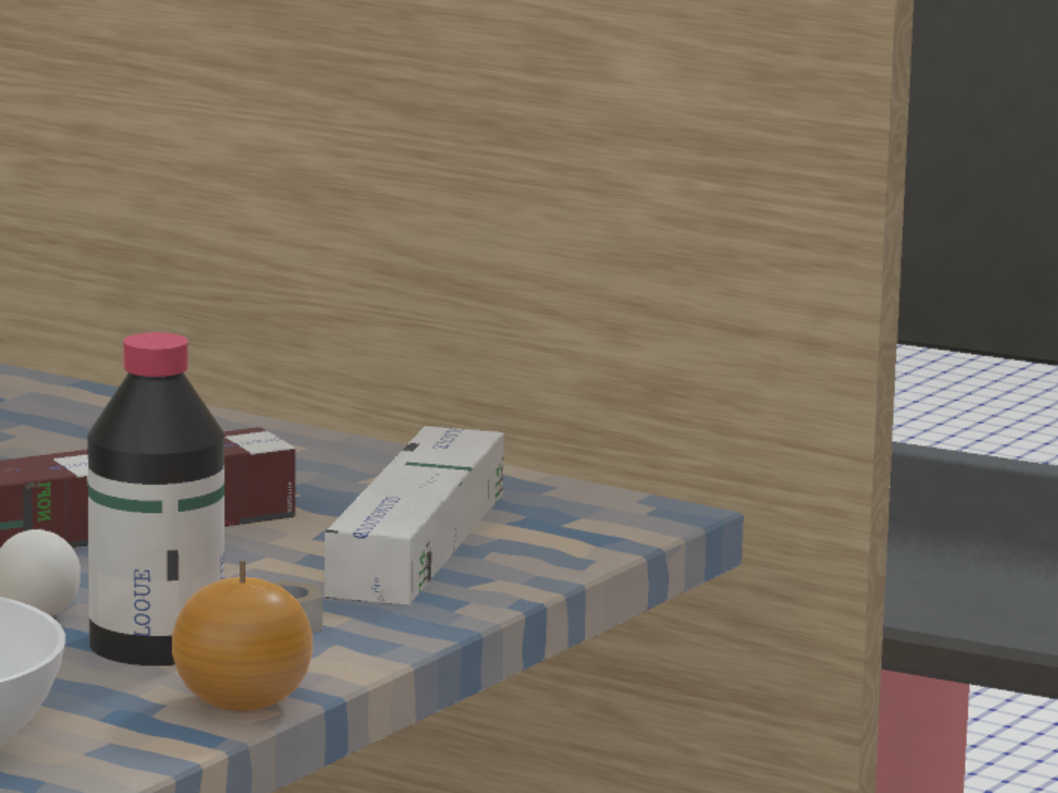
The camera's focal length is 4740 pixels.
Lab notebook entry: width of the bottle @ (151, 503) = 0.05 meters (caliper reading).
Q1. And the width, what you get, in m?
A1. 0.05

